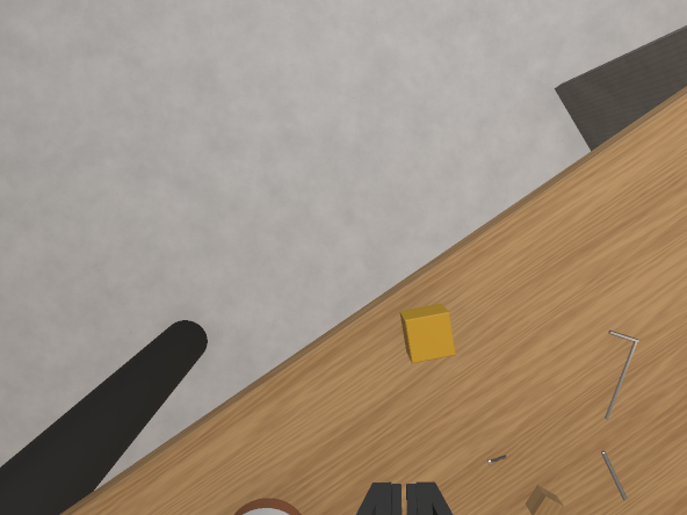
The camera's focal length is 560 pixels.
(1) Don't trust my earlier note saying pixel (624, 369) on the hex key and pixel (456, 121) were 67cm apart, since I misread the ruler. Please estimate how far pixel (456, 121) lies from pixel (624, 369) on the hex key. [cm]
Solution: 81.8
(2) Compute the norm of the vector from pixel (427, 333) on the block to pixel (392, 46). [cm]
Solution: 89
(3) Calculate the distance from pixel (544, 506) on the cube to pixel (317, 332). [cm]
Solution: 80.9
